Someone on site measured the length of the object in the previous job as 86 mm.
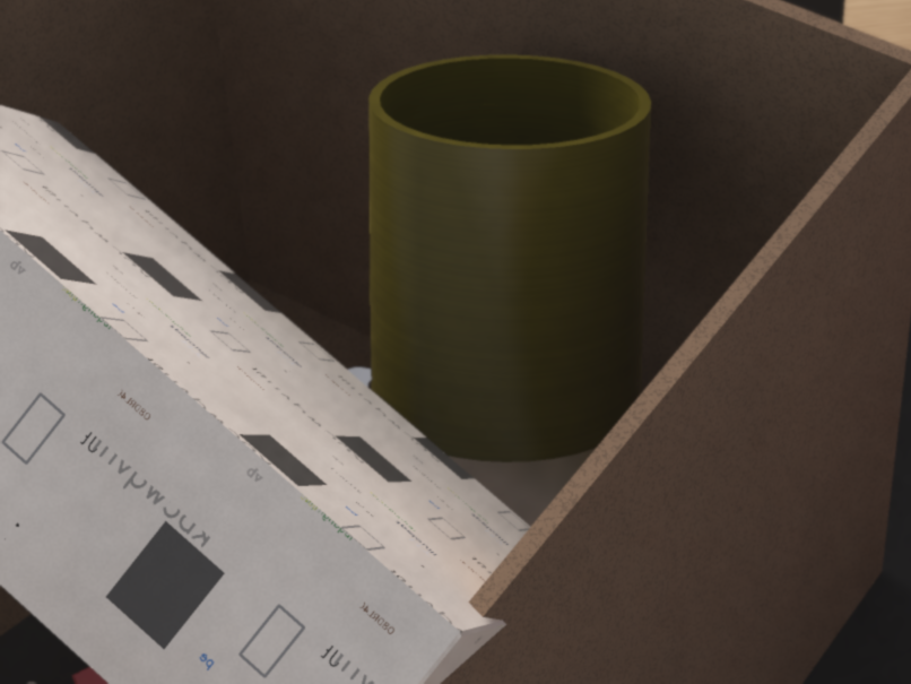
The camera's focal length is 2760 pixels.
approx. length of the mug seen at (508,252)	121 mm
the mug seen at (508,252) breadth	77 mm
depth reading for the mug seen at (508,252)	743 mm
